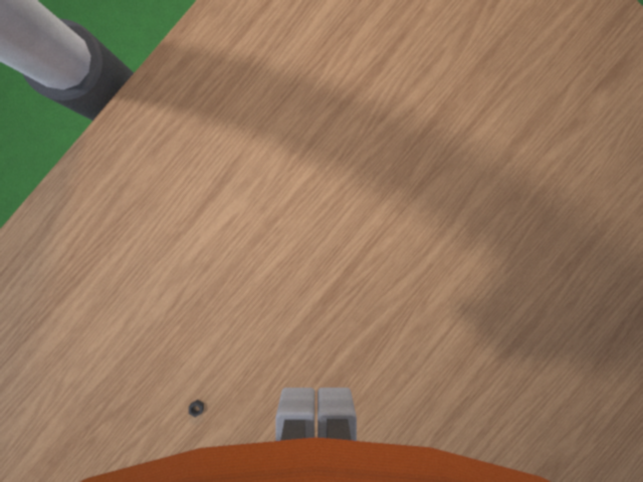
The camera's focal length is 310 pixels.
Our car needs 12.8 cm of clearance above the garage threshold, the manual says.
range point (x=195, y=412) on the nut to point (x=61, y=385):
16.4 cm
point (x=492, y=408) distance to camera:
41.3 cm
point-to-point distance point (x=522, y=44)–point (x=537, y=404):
46.7 cm
